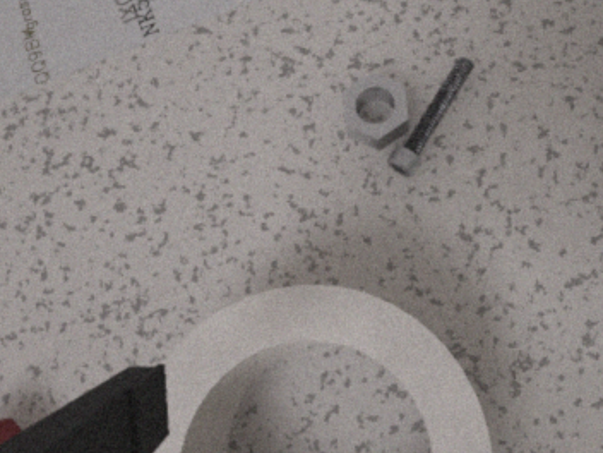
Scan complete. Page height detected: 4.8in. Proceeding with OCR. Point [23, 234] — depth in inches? ~10.4in
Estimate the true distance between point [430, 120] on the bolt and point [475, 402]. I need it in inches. ~4.5in
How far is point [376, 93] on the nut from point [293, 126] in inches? ~1.5in
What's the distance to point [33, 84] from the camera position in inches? ~11in
